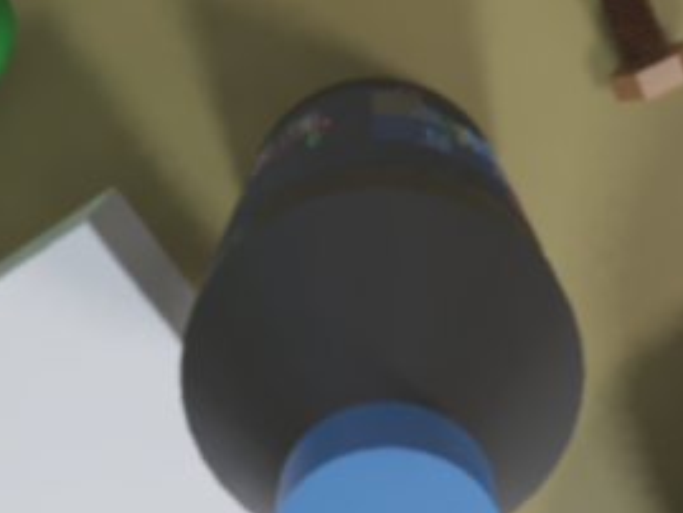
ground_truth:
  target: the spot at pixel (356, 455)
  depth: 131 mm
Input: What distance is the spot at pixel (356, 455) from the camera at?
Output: 131 mm
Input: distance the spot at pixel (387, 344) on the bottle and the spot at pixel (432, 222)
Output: Approximately 25 mm
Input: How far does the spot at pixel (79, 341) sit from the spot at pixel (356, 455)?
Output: Approximately 156 mm
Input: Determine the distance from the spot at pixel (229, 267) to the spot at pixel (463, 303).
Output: Approximately 39 mm
